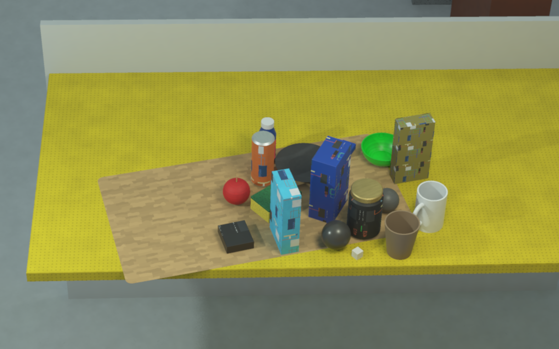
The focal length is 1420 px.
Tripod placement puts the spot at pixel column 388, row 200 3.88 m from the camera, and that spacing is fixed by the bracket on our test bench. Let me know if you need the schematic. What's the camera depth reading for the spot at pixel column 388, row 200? 3.88 m
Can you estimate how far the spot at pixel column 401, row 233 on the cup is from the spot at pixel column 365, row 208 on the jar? 0.13 m
